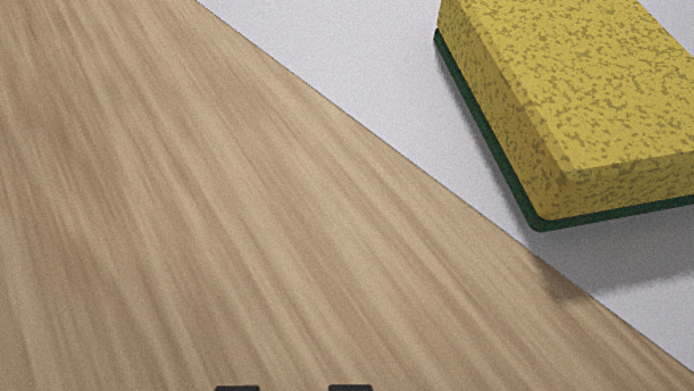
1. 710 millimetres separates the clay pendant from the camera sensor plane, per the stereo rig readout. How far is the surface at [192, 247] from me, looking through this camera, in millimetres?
134
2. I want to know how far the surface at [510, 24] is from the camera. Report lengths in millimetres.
150
